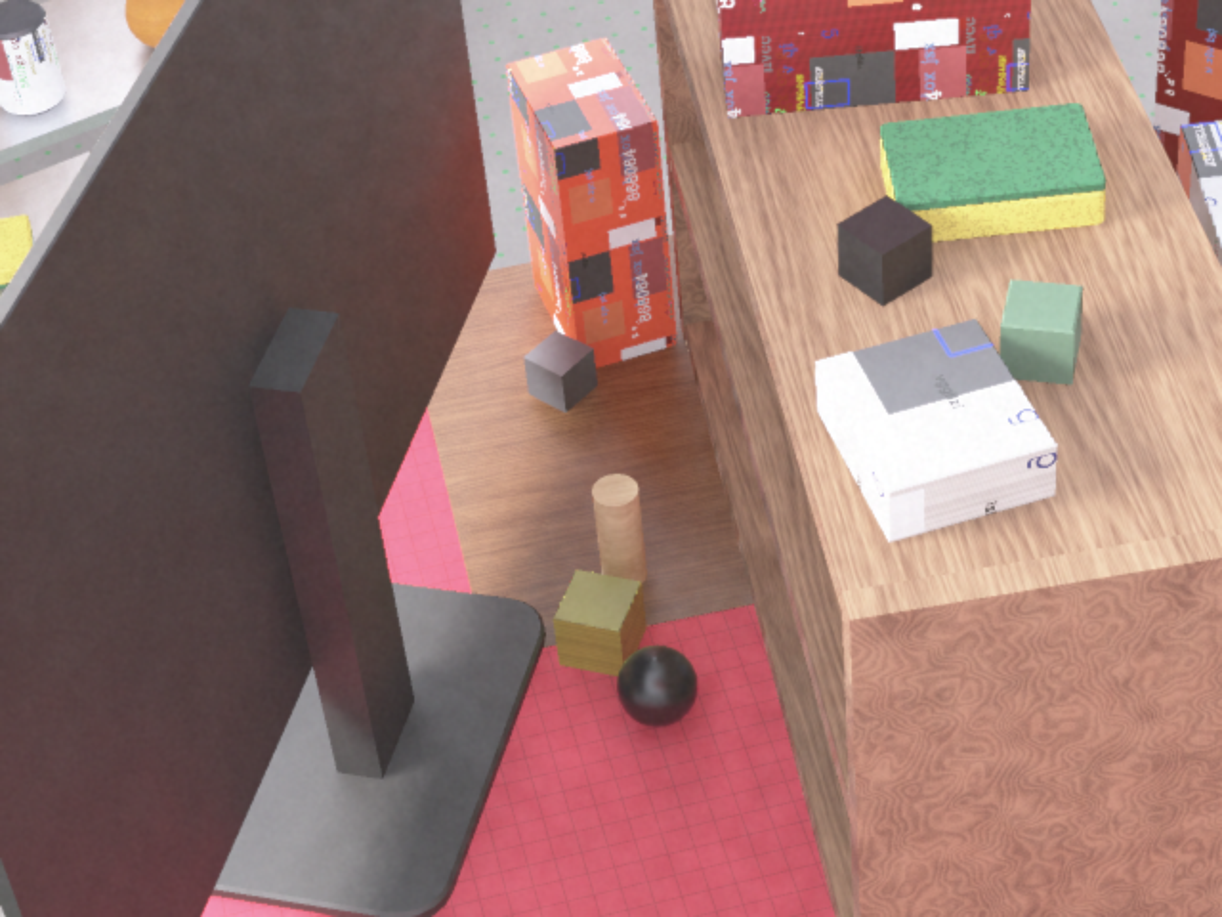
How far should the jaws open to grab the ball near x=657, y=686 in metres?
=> 0.041
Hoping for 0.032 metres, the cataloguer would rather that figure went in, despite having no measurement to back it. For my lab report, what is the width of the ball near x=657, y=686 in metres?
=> 0.041
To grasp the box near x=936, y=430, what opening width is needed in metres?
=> 0.08
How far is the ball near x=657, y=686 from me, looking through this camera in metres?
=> 1.452
